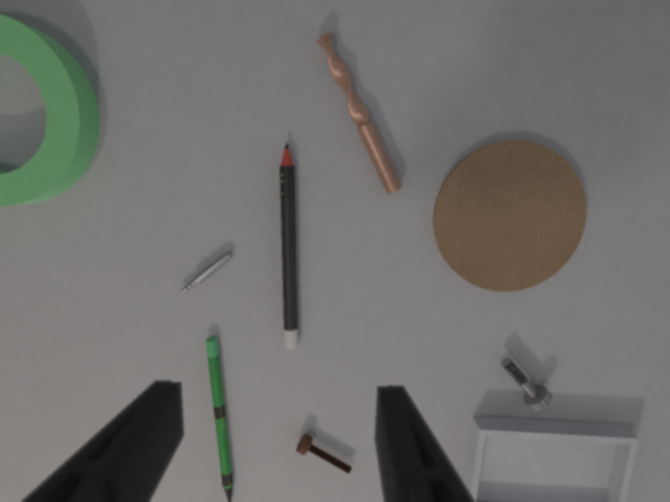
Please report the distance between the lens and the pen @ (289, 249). around 30.5 cm
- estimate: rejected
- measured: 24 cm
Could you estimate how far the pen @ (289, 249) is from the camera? 24 cm
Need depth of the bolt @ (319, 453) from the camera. around 26.4 cm
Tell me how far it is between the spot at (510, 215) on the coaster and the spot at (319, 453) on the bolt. around 17.4 cm
